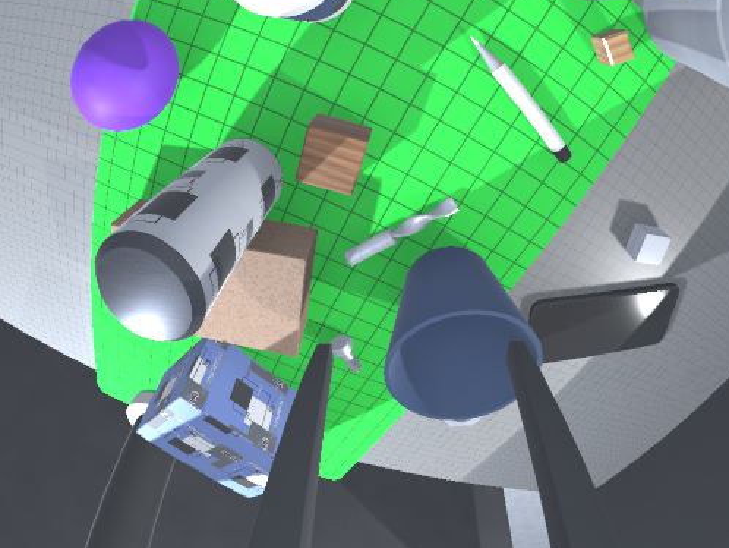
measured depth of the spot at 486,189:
25 cm
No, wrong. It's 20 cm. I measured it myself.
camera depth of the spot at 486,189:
20 cm
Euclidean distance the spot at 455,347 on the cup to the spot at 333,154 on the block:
13 cm
